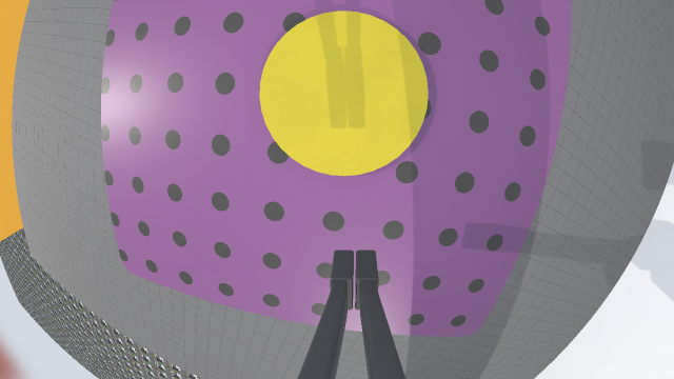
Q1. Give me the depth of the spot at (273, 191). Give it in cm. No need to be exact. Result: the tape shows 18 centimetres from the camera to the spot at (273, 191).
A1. 18

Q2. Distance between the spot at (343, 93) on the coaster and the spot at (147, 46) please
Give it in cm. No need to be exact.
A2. 15

